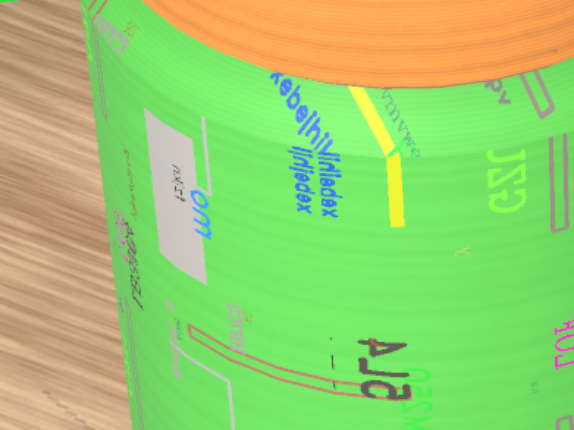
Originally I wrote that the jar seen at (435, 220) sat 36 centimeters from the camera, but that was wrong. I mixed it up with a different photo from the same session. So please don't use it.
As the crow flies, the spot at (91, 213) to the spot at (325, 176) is 19 centimeters.
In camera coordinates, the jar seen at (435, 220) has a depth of 43.8 centimeters.
